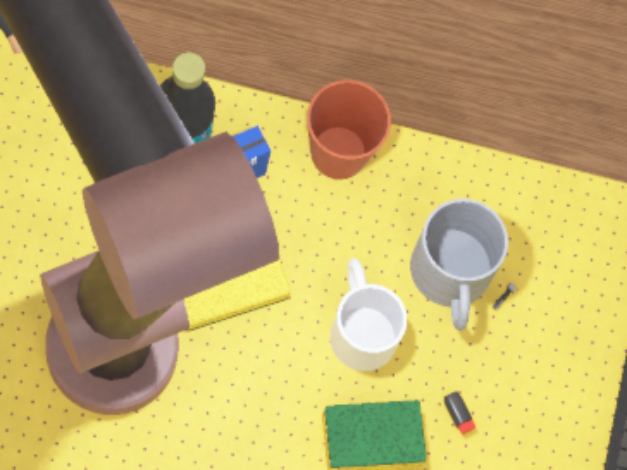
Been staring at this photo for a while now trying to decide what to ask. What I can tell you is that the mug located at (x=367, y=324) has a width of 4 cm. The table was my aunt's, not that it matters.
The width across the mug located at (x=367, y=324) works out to 4 cm.
